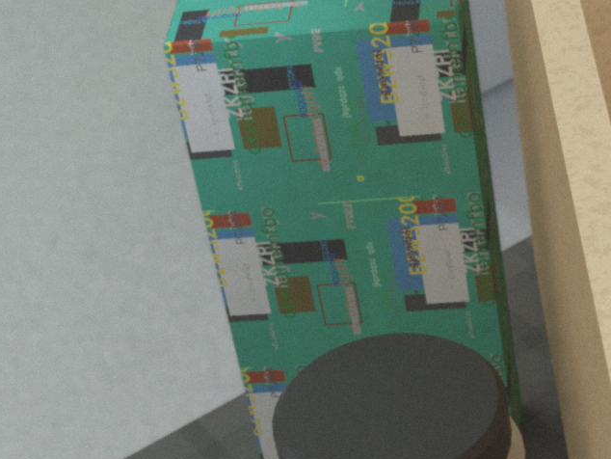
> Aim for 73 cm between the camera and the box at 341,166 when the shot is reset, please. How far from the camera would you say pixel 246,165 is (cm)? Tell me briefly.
It's about 57.1 cm away.
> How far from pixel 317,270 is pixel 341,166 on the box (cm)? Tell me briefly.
approx 4 cm
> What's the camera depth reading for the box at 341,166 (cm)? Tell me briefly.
Its depth is about 56.7 cm.
